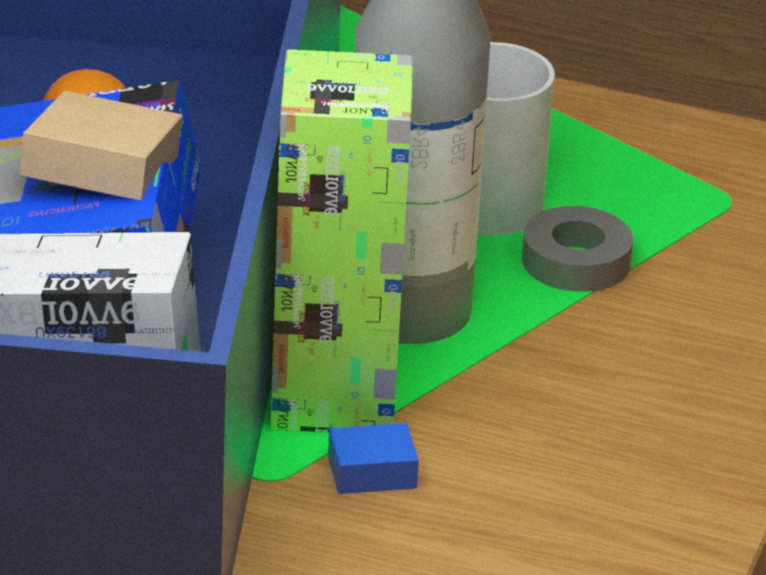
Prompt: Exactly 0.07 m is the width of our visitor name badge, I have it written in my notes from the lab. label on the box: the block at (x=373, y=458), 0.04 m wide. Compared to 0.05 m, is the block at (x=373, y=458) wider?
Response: No.

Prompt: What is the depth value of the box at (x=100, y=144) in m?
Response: Roughly 1.62 m.

